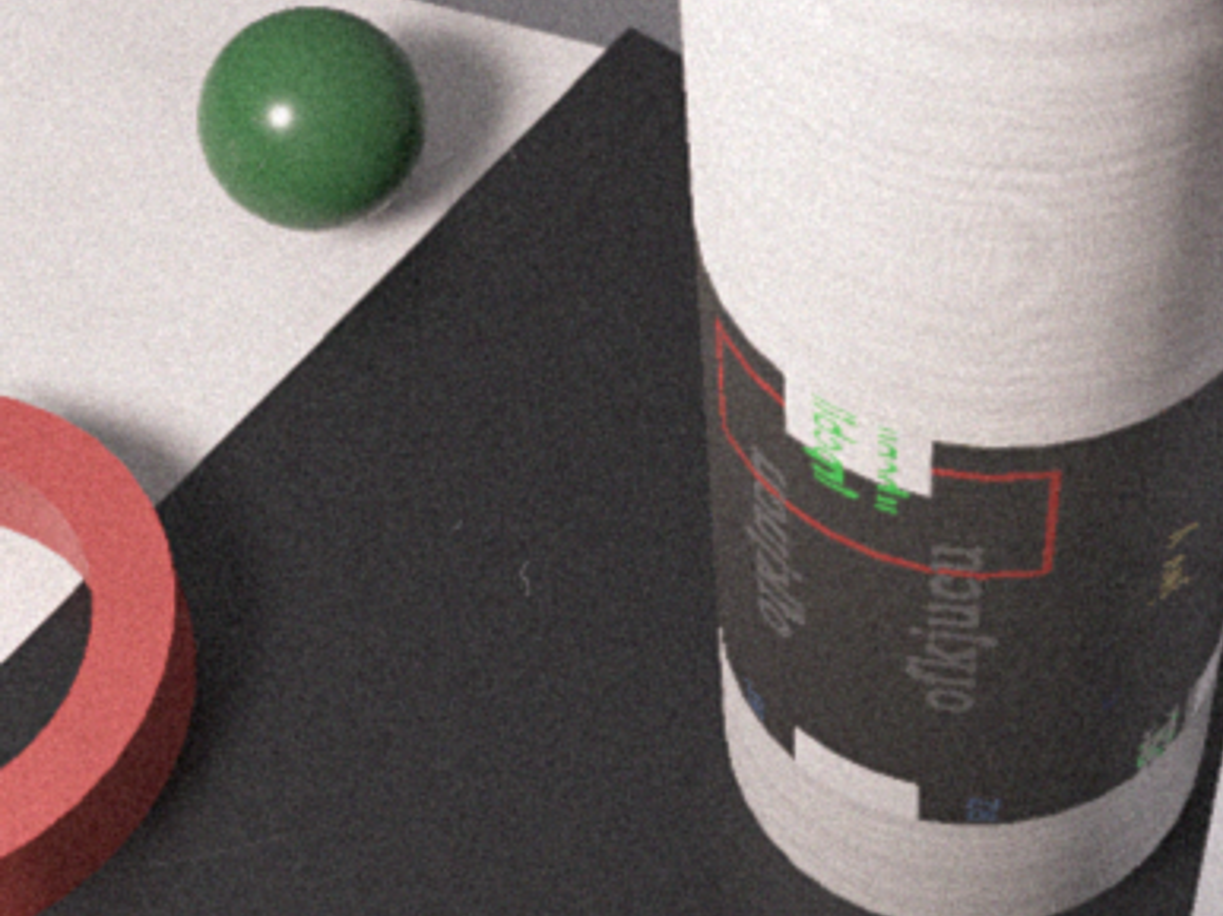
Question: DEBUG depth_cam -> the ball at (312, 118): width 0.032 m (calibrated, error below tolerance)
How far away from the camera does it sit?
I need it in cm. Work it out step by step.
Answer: Physical size ≈ 3.2 cm (from the question)
Edges: (198, 118), (426, 118)
Size in the image = 426 - 198 = 228 px
Focal length ≈ 3260 px
Distance = focal length * physical size / size in the image = 3260 * 3.2 / 228 = 45.8 cm
